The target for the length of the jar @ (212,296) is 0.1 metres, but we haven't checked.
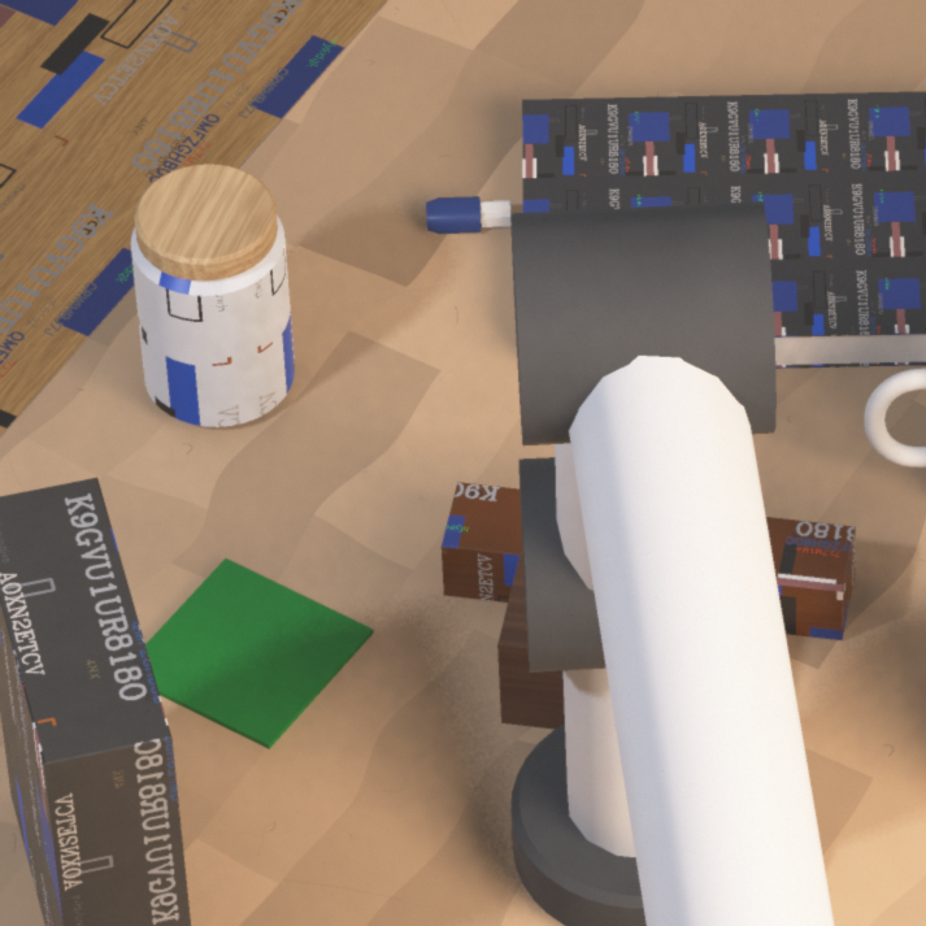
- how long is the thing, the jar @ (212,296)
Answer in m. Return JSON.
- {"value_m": 0.13}
